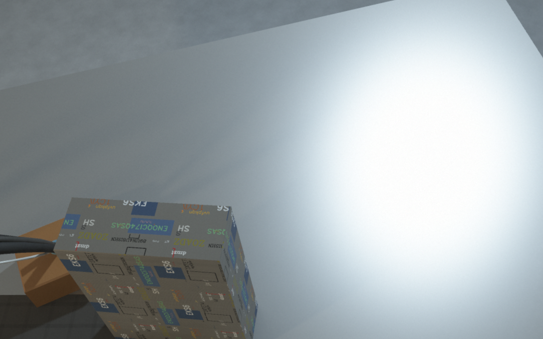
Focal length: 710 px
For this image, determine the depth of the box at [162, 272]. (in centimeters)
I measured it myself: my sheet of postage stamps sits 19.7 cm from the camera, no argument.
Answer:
Around 69.1 cm.
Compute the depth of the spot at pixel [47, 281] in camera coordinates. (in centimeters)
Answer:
87.3 cm or so.
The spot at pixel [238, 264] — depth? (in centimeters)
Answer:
It's about 74.1 cm away.
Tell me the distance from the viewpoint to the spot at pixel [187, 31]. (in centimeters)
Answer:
The depth is 240.1 cm.
